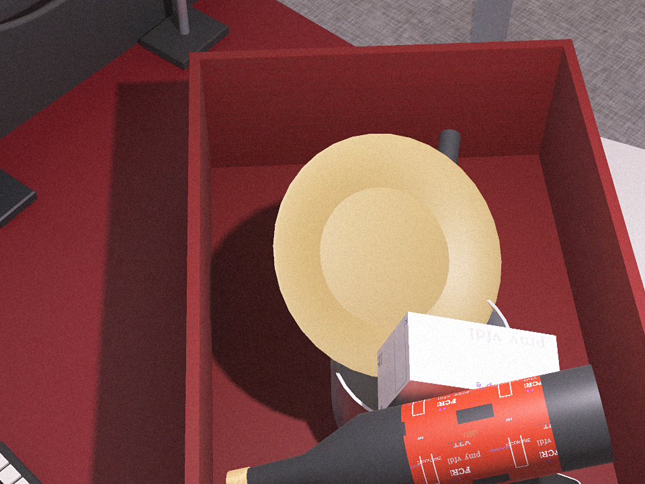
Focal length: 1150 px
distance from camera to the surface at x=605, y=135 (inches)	95
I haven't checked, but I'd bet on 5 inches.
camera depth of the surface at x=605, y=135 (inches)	95
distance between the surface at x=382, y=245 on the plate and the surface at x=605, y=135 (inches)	57
